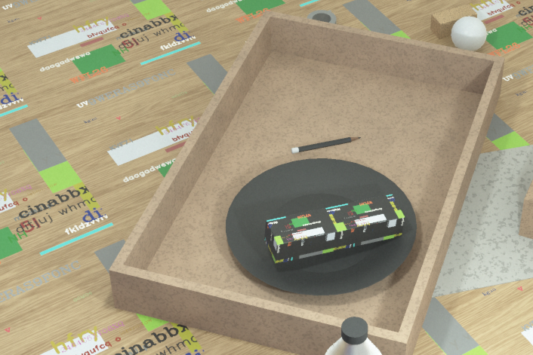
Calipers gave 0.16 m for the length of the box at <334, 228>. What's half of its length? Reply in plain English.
Going by the figure you gave, it's 0.08 m.
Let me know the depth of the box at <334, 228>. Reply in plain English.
The depth is 1.45 m.
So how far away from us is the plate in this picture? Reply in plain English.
1.56 m.
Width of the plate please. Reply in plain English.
0.22 m
